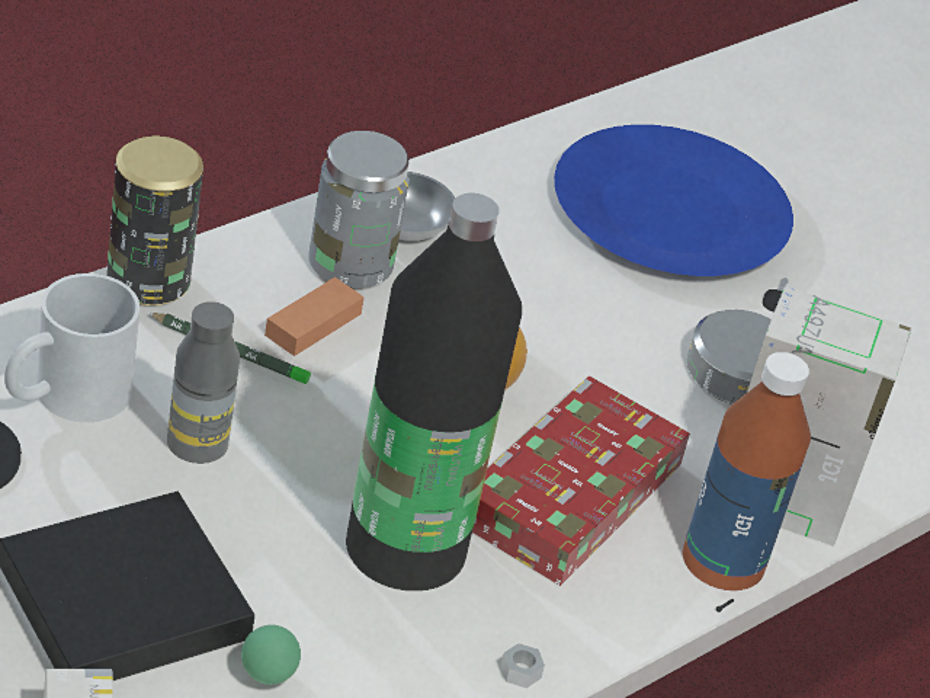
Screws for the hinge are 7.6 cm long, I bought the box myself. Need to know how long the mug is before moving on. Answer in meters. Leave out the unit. 0.11
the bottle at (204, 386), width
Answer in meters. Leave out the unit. 0.05
